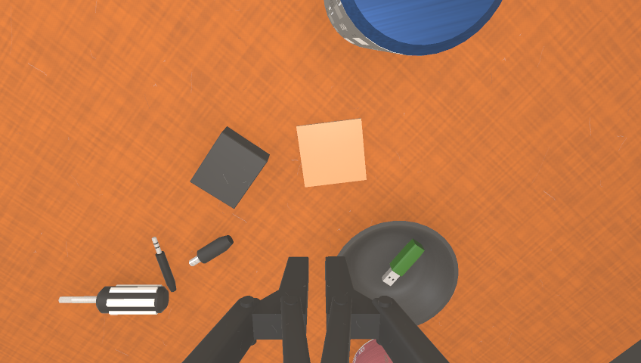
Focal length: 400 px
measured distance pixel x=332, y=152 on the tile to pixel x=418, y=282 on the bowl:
128 millimetres
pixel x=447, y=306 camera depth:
336 millimetres
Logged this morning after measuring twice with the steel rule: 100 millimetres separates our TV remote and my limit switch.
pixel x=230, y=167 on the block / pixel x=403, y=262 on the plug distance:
145 millimetres
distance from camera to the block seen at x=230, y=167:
272 millimetres
